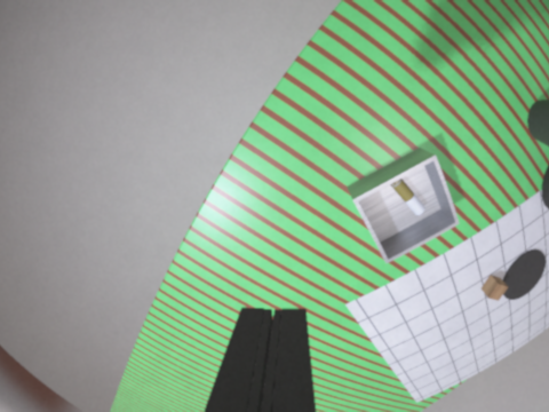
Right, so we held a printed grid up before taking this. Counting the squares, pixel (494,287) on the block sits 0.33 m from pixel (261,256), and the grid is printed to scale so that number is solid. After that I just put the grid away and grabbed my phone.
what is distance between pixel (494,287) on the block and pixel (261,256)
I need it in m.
0.33 m
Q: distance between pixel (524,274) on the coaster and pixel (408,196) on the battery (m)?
0.275 m
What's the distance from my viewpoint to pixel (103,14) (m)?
0.95 m
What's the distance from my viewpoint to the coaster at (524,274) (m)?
0.314 m
